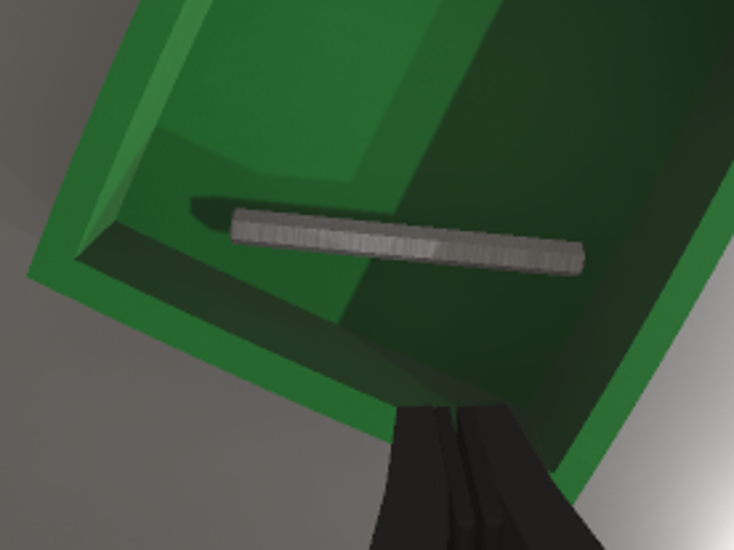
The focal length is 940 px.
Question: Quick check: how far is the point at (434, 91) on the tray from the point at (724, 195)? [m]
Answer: Approx. 0.067 m.

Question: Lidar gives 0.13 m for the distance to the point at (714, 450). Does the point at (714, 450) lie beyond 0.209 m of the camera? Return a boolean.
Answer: False

